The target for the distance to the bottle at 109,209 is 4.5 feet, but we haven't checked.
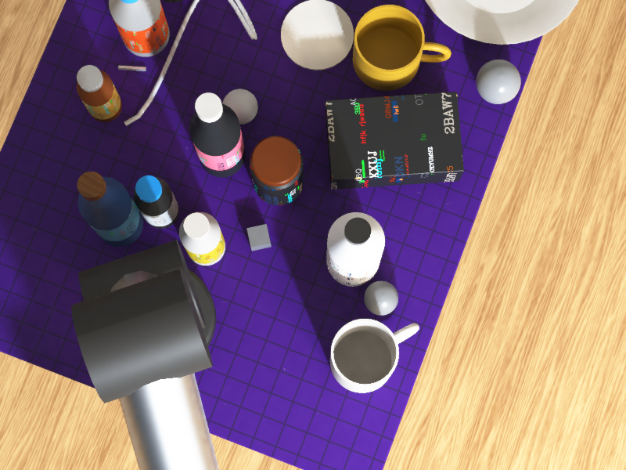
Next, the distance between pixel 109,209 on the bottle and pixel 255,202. 0.8 feet
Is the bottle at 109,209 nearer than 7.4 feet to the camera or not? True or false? True
